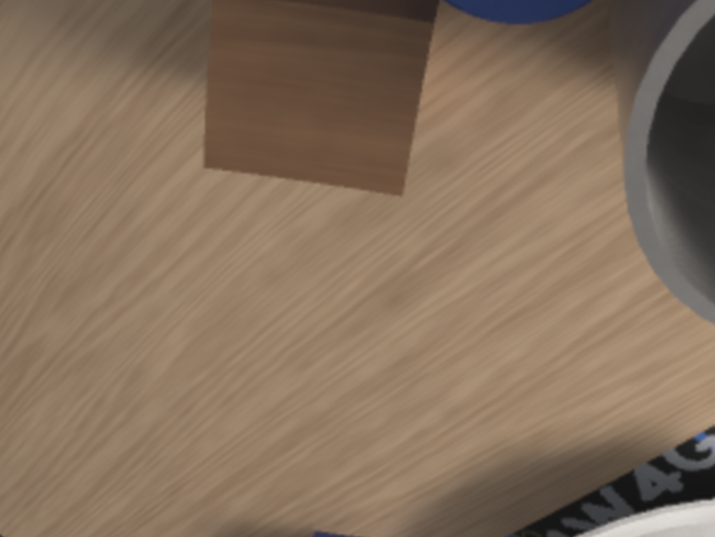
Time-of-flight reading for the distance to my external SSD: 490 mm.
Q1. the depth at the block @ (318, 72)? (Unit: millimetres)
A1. Its depth is about 142 mm.

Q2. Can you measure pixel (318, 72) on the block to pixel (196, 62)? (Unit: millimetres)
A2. roughly 55 mm

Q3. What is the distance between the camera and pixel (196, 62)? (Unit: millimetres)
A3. Approximately 186 mm.

